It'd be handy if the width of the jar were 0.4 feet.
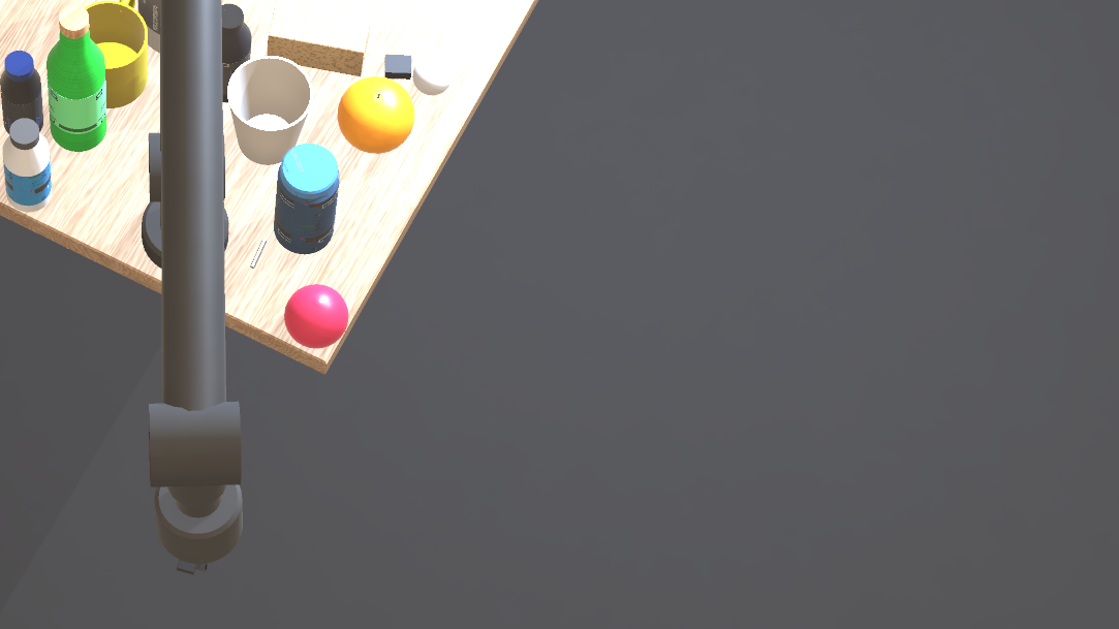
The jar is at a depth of 10.5 feet.
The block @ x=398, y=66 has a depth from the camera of 11.2 feet.
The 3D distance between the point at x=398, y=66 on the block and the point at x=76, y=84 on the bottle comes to 1.2 feet.
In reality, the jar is 0.2 feet wide.
